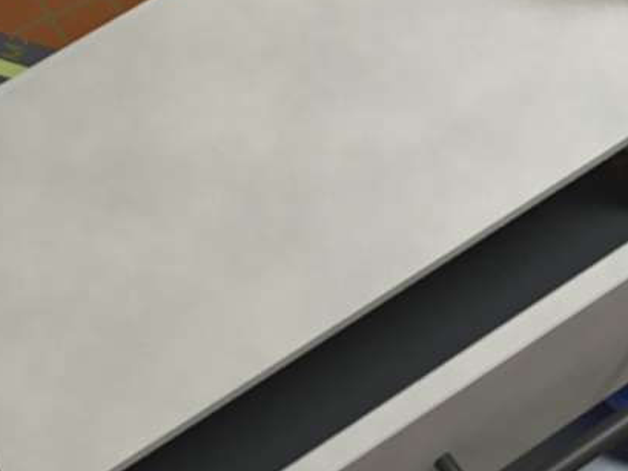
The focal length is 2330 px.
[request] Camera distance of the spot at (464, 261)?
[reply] Close to 104 cm.
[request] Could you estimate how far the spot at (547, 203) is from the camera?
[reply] Maybe 105.4 cm.
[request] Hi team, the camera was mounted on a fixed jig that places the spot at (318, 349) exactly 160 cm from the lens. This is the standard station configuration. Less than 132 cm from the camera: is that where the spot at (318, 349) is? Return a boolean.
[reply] false
